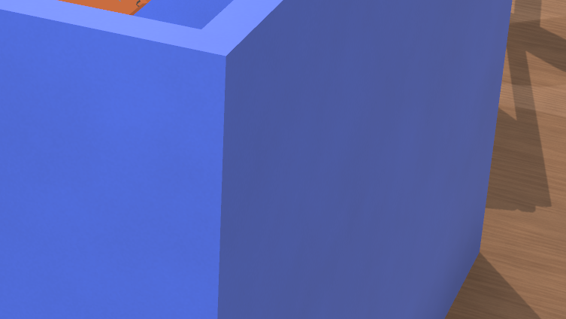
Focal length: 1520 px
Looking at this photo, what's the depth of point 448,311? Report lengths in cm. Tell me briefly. Somewhere near 62.4 cm.
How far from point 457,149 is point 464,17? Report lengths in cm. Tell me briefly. Close to 6 cm.
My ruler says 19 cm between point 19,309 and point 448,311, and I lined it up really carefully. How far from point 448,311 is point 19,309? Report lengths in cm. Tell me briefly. 19 cm, going by the figure you gave.
